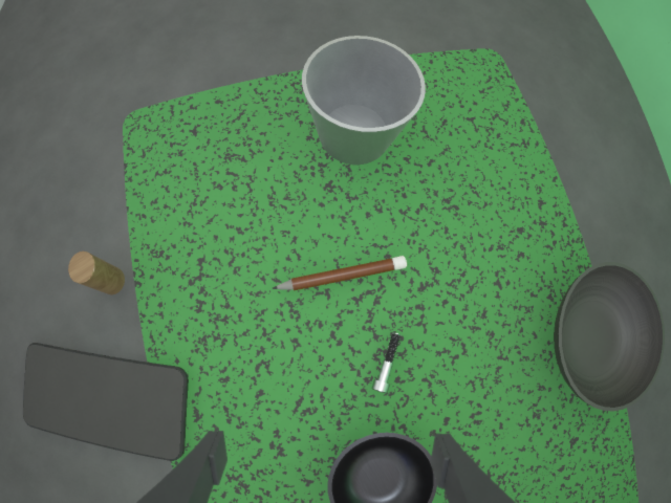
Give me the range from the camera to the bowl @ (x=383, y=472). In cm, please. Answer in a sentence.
It's about 28.2cm away.
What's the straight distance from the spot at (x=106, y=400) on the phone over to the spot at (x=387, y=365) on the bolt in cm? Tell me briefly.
Roughly 22.1cm.
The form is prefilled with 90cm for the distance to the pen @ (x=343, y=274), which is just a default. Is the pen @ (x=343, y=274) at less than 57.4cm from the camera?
yes
